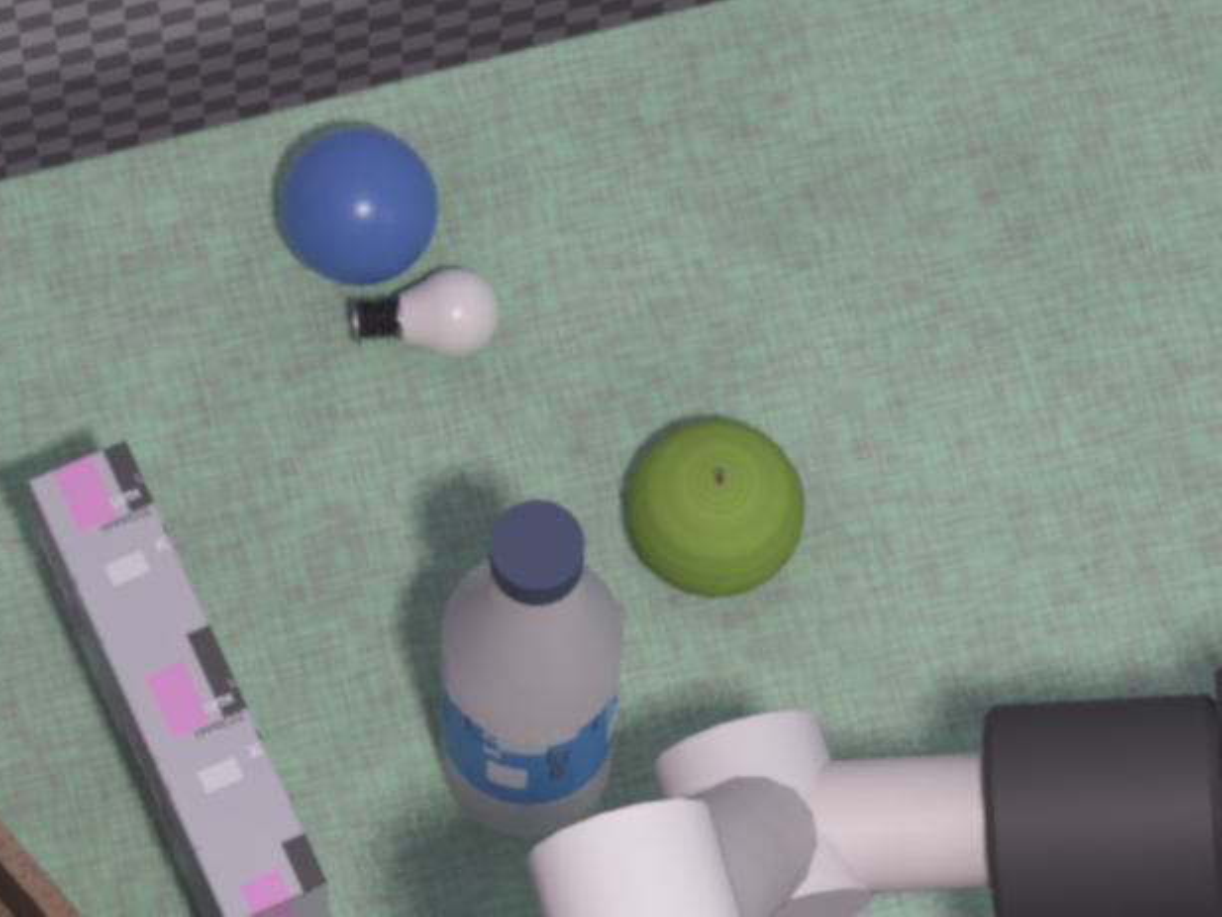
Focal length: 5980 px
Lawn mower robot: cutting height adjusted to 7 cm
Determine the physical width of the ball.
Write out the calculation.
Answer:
Depth ≈ 212.5 cm
Edge pixels: (304, 151), (414, 262)
Apparent span = √((414 − 304)² + (262 − 151)²) = 156 px
Real span = depth × apparent span / focal length = 212.5 × 156 / 5980 = 5.5 cm
